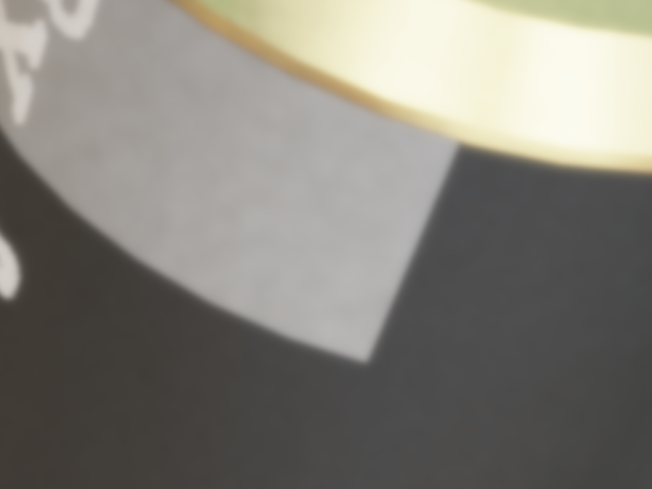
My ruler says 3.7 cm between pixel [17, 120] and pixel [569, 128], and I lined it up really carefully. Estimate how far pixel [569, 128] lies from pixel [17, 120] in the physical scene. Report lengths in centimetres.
3.7
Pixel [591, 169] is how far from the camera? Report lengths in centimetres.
14.6
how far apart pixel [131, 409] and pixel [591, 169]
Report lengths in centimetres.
3.6
